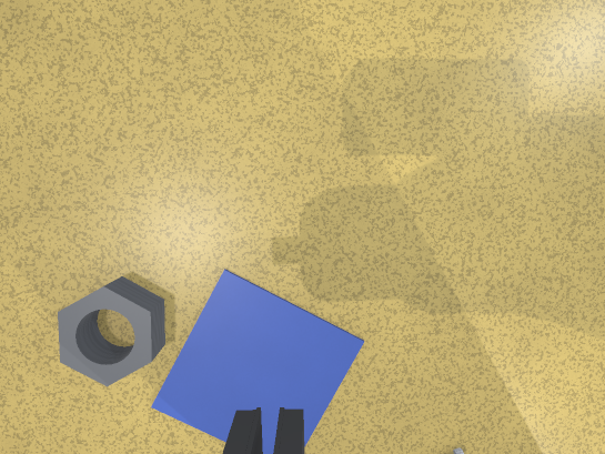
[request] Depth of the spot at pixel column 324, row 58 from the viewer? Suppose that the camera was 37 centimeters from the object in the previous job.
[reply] 19 centimeters.
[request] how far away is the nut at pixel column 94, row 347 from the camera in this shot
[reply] 19 centimeters.
